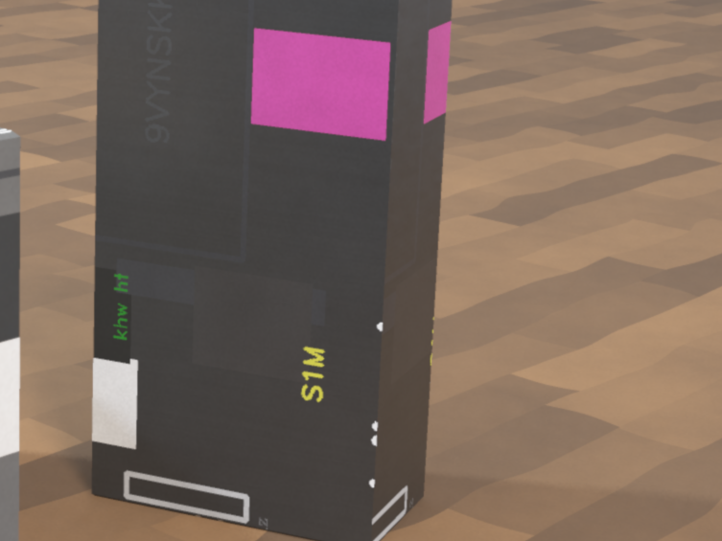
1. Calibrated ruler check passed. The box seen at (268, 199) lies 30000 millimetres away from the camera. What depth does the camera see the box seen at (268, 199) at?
Roughly 540 millimetres. The 30000 millimetres figure must have the wrong number or unit.
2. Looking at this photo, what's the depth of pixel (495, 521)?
580 millimetres
